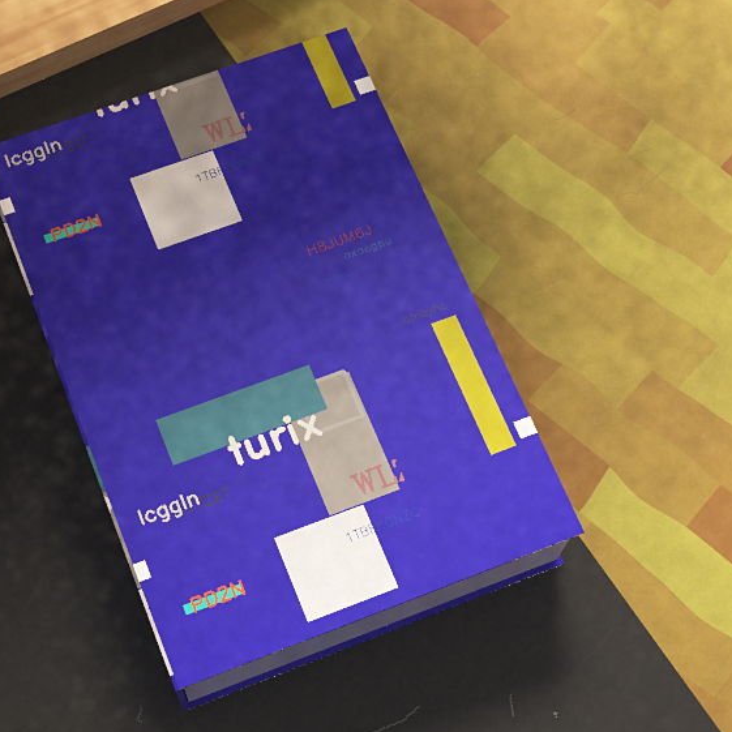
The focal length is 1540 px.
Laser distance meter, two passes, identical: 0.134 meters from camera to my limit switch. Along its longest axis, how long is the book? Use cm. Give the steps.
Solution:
Depth ≈ 47.3 cm
Opposite edges: (181, 82), (387, 632)
Size in pixels = √((387 − 181)² + (632 − 82)²) = 587 px
Actual size = depth × size in pixels ÷ focal length = 47.3 × 587 ÷ 1540 = 18.0 cm
